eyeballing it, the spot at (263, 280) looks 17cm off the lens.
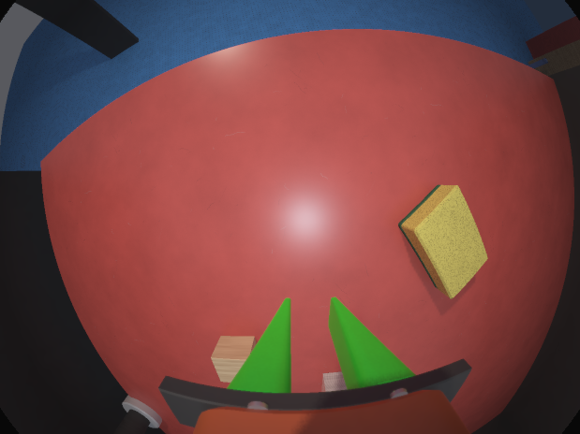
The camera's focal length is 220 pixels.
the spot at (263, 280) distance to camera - 19.5cm
